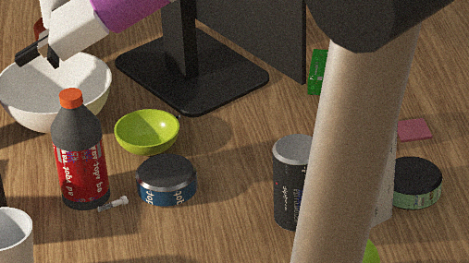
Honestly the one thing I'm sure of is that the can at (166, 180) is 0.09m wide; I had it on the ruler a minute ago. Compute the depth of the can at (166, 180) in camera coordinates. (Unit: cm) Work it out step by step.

True span = 9.0 cm (as stated)
Edge pixels: (136, 180), (196, 180)
Span in pixels = 196 − 136 = 60 px
Focal length ≈ 1150 px
Depth = focal length × true span / span in pixels = 1150 × 9.0 / 60 = 172.5 cm
